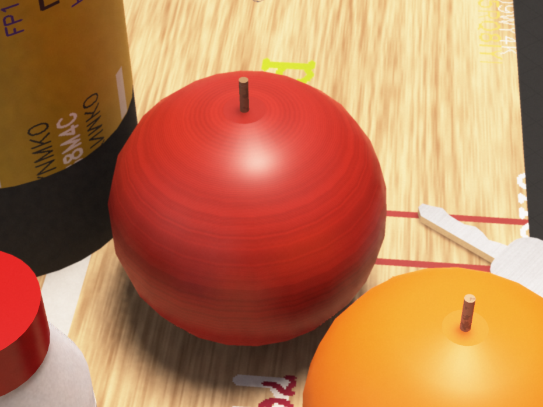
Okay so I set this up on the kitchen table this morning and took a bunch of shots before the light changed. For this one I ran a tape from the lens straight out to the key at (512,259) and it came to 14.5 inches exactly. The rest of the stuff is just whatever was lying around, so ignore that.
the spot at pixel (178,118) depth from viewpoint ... 12.4 inches
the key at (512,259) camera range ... 14.5 inches
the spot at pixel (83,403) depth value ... 9.9 inches
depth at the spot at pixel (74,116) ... 13.3 inches
